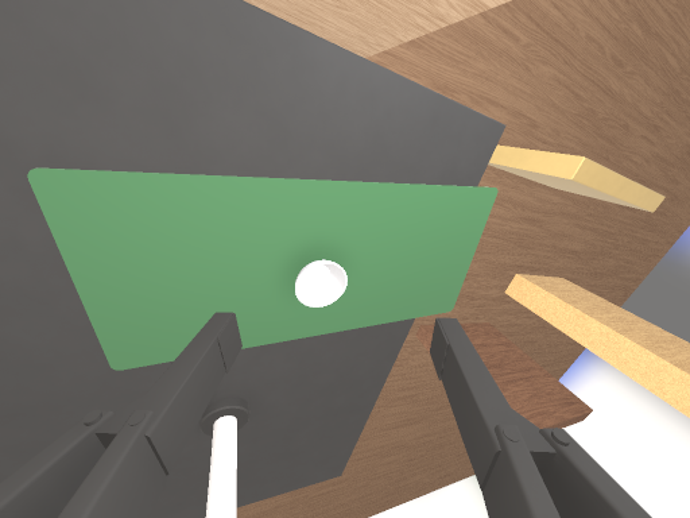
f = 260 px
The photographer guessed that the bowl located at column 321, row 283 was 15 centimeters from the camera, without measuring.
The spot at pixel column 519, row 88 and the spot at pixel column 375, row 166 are 148 centimeters apart.
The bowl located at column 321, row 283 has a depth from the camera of 45 centimeters.
